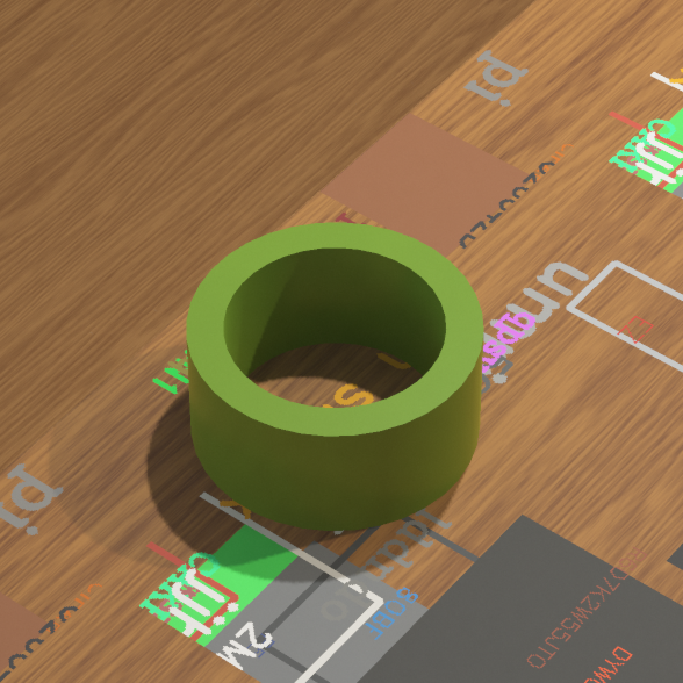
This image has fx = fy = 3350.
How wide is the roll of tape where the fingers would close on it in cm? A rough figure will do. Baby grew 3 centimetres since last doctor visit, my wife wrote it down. 10
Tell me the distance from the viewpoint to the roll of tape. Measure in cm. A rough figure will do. 119
